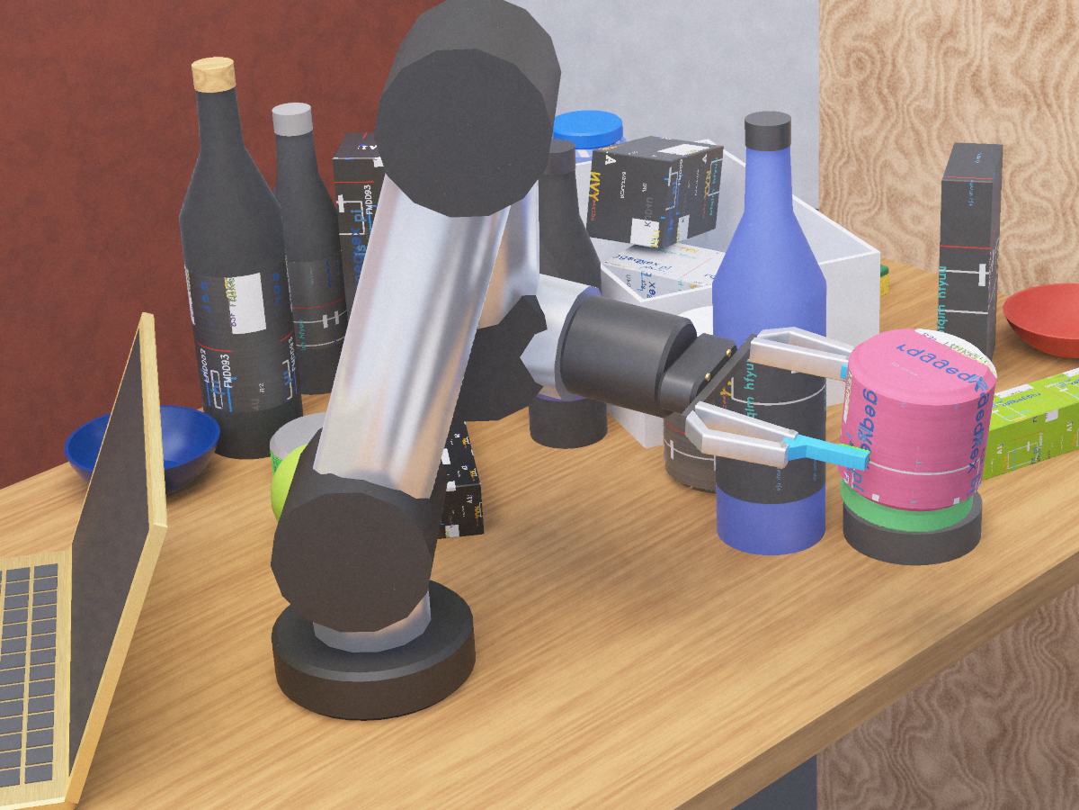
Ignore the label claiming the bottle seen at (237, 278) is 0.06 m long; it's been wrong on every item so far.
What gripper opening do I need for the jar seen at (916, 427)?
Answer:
0.08 m
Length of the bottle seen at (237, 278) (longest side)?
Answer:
0.31 m
